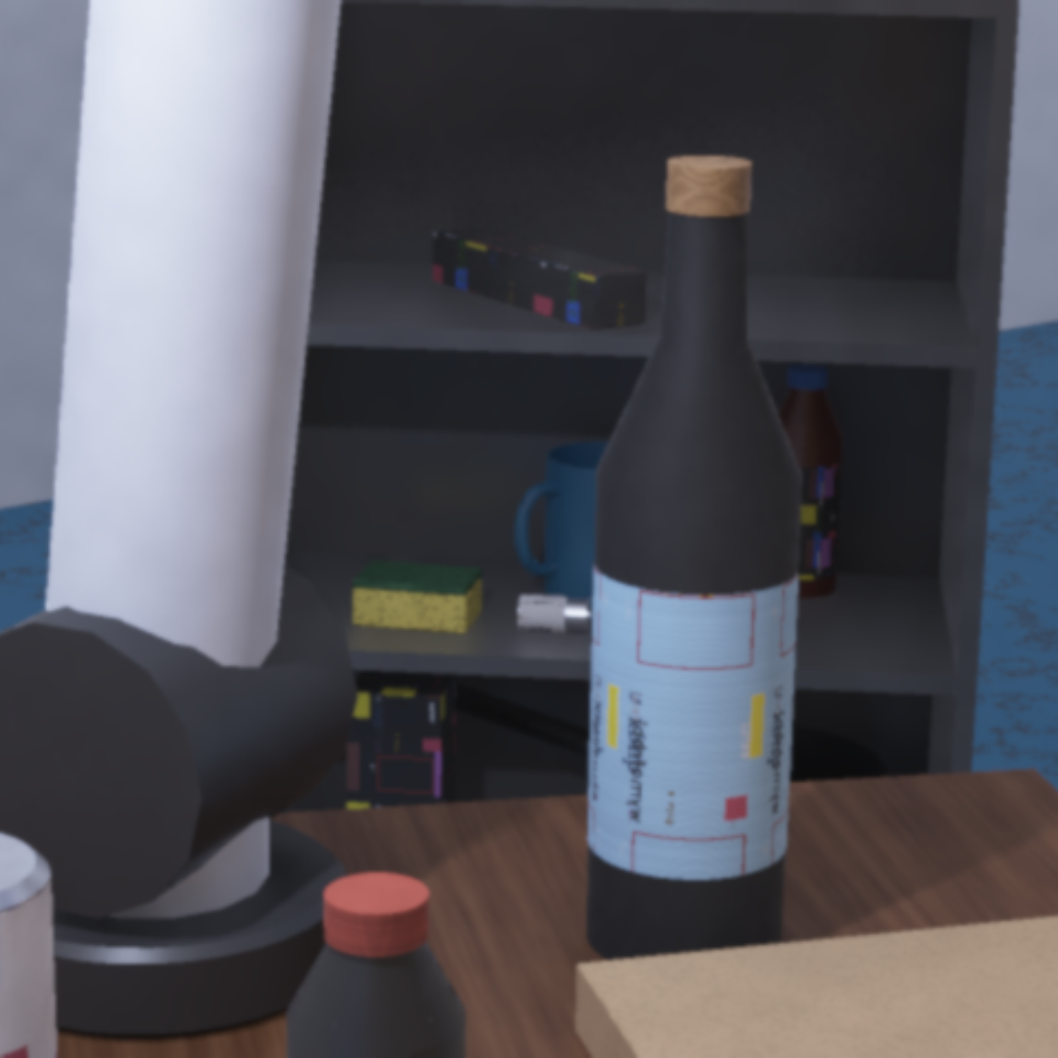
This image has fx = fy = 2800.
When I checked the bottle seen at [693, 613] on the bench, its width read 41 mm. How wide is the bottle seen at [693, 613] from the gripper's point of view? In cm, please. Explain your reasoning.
Real size ≈ 4.1 cm (from the question)
There's nothing to calculate: the width is 4.1 cm.
